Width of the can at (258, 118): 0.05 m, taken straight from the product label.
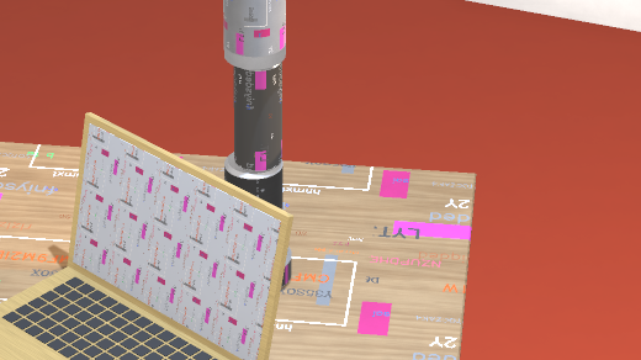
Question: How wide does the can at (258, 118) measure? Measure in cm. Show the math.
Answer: Physical size ≈ 5.0 cm (as stated)
Answer: 5.0 cm
